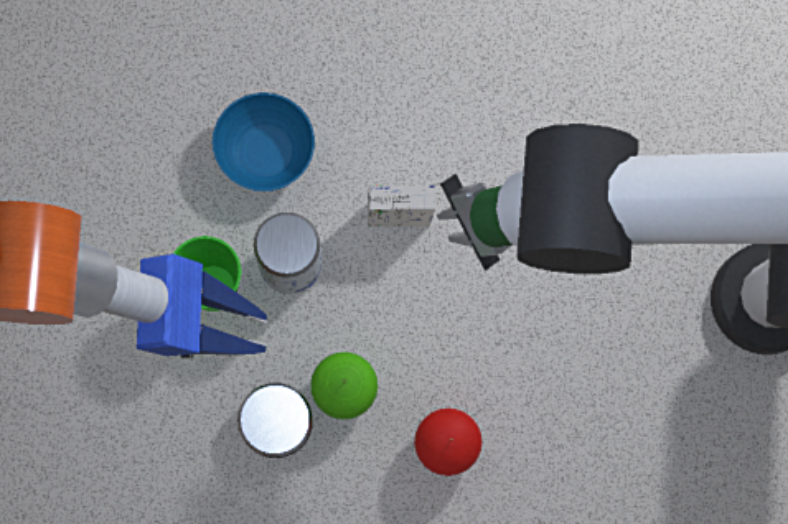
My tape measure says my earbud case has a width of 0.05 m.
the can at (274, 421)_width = 0.08 m
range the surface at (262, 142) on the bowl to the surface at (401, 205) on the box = 0.2 m
